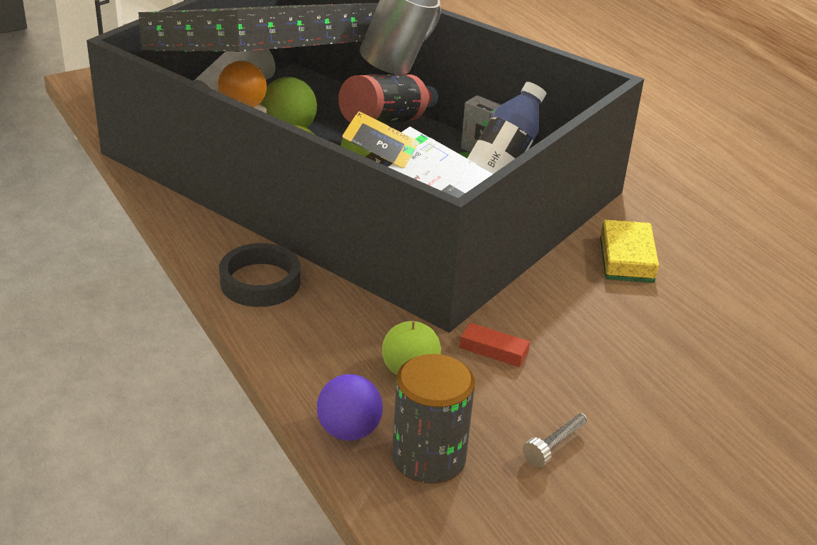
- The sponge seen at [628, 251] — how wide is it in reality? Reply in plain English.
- About 6.6cm.
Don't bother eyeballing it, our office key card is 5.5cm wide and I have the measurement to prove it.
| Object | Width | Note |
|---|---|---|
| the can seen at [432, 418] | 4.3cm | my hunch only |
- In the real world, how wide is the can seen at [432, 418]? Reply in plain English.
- Something like 7.2cm.
